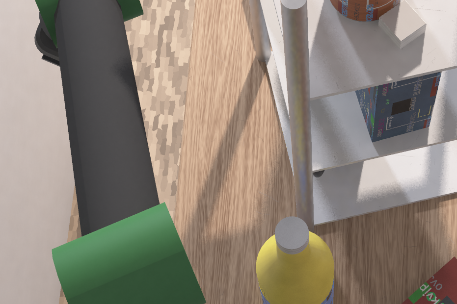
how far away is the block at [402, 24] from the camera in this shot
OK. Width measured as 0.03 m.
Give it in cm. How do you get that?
Physical span = 3.0 cm, as given
Endpoints: (388, 36), (415, 12)
Span in the image = sqrt((415 - 388)^2 + (36 - 12)^2) = 36 px
Focal length ≈ 1140 px
Distance from the camera = focal length * physical span / span in the image = 1140 * 3.0 / 36 = 95.0 cm
